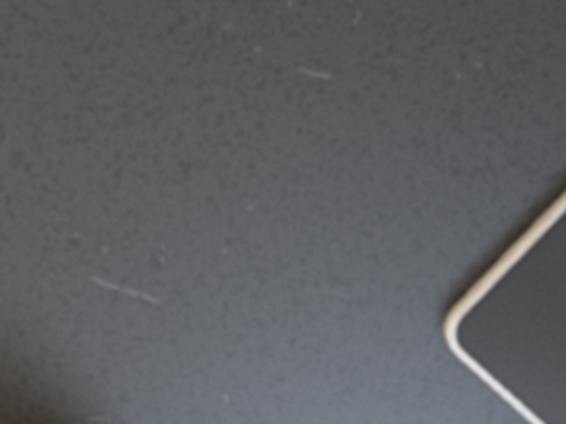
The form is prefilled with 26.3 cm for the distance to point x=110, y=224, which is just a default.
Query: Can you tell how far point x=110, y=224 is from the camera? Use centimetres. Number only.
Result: 40.5
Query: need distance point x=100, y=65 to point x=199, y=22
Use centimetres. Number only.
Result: 3.5
